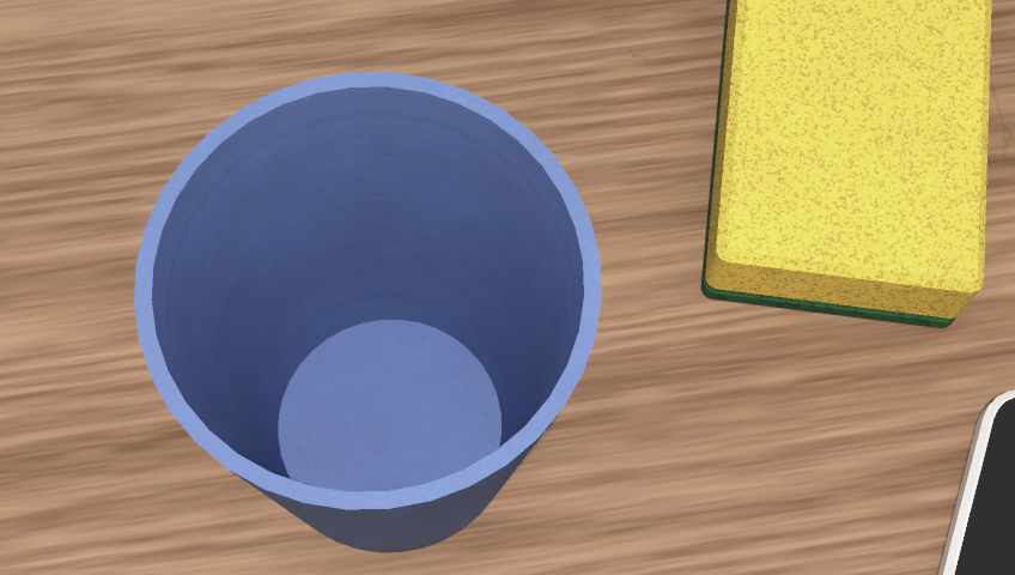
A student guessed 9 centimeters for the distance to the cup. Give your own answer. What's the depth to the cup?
37.5 centimeters
